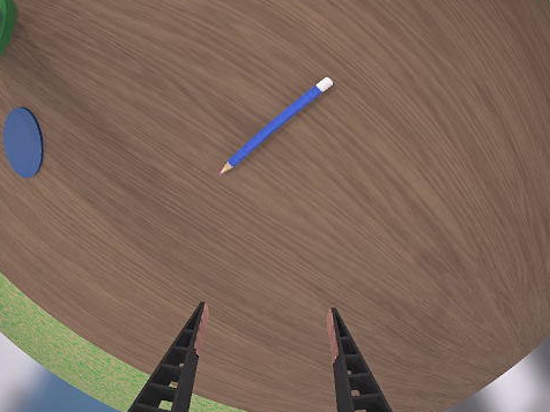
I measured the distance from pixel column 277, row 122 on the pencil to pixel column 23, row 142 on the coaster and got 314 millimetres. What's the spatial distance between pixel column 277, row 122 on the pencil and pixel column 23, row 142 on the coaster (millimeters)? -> 314 millimetres
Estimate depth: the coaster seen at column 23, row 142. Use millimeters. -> 208 millimetres
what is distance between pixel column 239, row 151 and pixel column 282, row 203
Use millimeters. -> 65 millimetres
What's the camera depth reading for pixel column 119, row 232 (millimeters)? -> 264 millimetres
